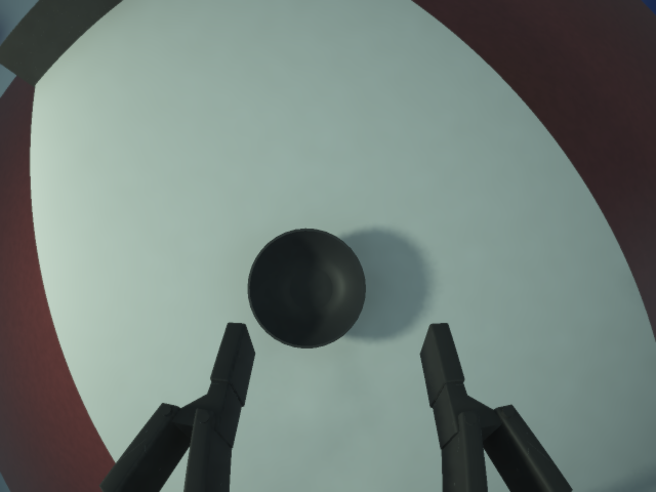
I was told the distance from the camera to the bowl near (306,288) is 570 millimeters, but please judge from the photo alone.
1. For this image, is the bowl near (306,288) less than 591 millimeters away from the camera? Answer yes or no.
Yes.
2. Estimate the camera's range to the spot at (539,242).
359 millimeters.
